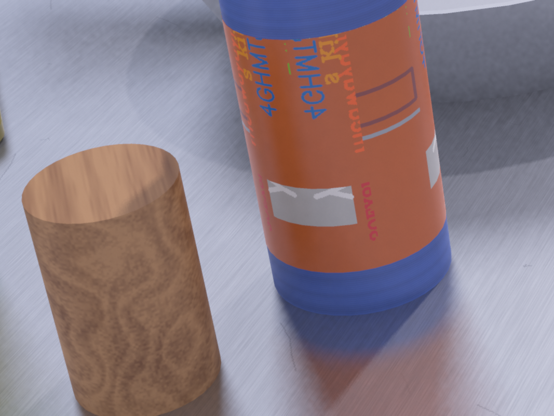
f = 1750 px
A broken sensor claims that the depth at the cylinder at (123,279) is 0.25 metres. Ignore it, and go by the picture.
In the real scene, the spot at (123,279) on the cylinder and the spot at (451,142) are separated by 0.17 metres, point to point.
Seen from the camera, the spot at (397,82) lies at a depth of 0.48 metres.
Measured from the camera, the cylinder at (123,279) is 0.46 metres away.
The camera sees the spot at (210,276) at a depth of 0.55 metres.
